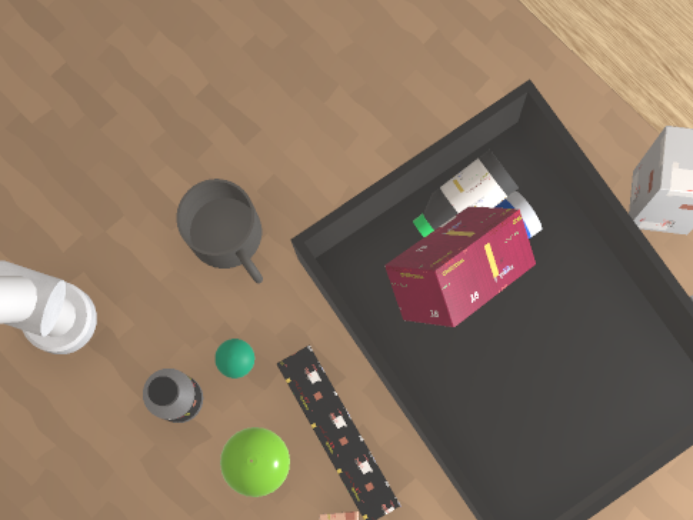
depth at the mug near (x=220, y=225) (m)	1.6
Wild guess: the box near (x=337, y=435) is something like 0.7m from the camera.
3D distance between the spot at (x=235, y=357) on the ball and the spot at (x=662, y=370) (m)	0.5
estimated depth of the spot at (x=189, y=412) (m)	1.5
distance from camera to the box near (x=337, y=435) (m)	1.5
